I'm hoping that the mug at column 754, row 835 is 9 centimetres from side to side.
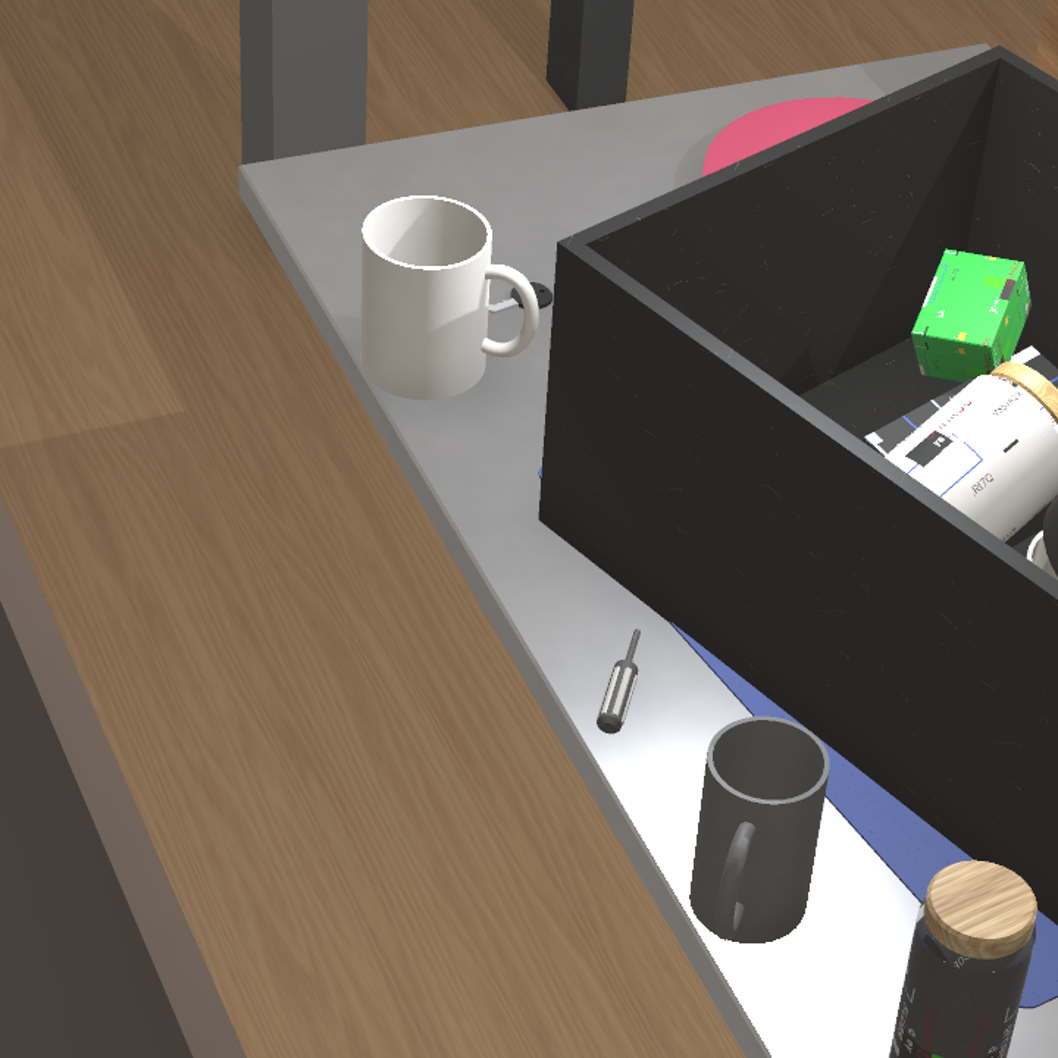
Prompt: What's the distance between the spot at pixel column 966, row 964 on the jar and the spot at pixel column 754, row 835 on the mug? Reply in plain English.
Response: A string stretched from the spot at pixel column 966, row 964 on the jar to the spot at pixel column 754, row 835 on the mug would measure 16 centimetres.

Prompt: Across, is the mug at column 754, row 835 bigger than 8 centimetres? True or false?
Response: False

